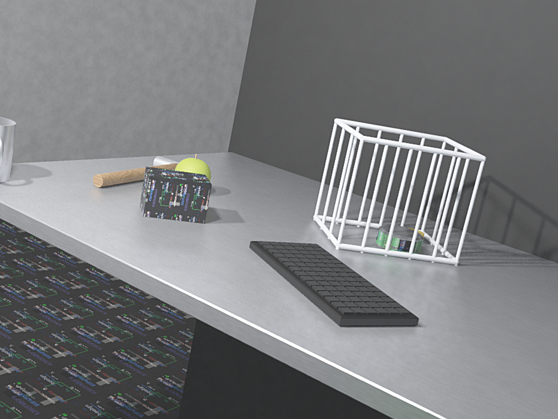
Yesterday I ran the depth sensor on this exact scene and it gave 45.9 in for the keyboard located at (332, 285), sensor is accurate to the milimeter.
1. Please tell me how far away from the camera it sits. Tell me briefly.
From what you told me, 45.9 in.
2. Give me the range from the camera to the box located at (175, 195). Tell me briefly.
53.9 in.
